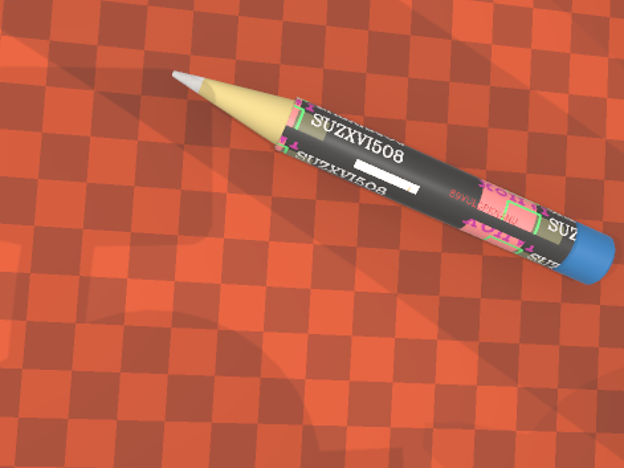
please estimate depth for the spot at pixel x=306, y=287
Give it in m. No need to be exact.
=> 0.2 meters.
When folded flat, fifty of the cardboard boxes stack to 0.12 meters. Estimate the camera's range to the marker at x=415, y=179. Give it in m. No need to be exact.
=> 0.19 meters.
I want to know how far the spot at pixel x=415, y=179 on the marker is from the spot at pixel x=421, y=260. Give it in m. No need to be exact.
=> 0.03 meters.
